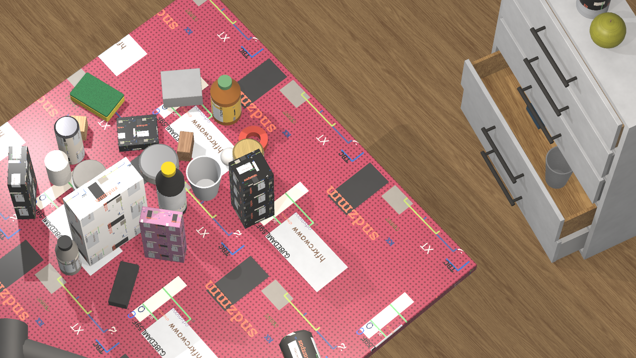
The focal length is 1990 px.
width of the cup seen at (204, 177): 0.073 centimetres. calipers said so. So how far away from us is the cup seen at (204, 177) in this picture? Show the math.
0.073 centimetres can't be right, so I'll go by the picture.
Real span ~ 7.1 cm
Edges: (187, 178), (220, 178)
Span in pixels = 220 - 187 = 33 px
Distance from the camera = focal length * real span / span in pixels = 1990 * 7.1 / 33 = 428.2 cm
